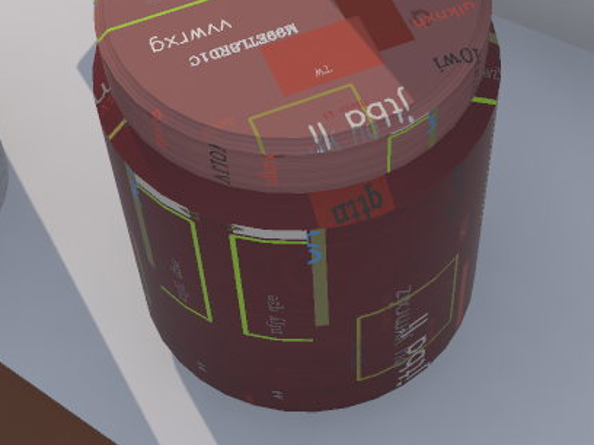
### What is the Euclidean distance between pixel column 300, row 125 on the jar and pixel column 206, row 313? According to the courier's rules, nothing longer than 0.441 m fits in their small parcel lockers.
Straight line: 0.061 m.

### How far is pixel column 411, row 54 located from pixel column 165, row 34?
0.042 m

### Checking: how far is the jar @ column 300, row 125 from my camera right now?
The jar @ column 300, row 125 sits about 0.221 m away.

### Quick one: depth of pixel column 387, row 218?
Its depth is about 0.237 m.

